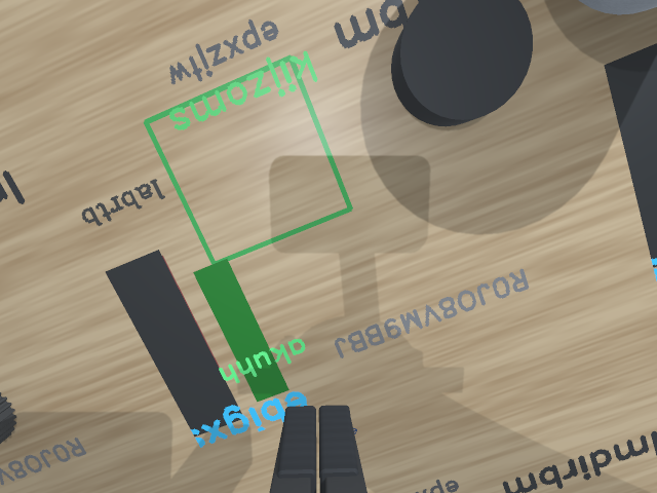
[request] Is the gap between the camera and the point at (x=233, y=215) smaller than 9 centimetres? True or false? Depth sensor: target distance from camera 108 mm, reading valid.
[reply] False.
